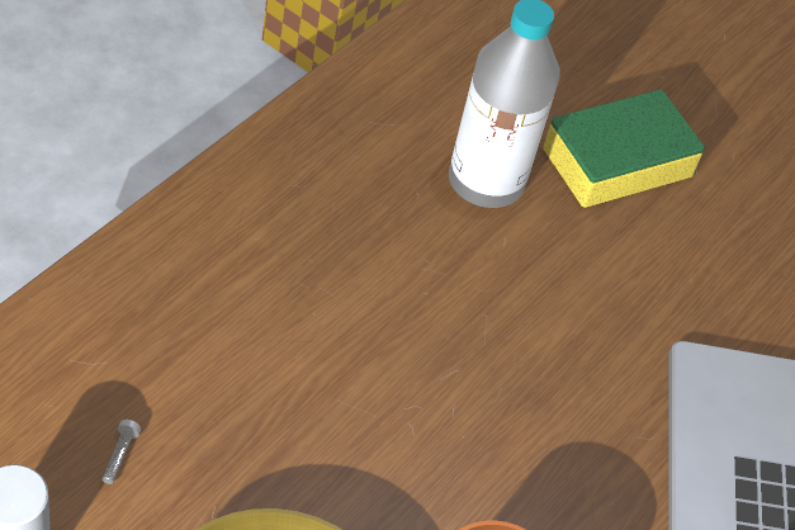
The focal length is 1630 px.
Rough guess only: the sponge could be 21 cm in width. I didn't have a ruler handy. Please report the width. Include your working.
Distance ≈ 134.7 cm
Edge pixels: (611, 103), (636, 192)
Size in pixels = √((636 - 611)² + (192 - 103)²) = 92 px
Real size = distance × size in pixels / focal length = 134.7 × 92 / 1630 = 7.6 cm
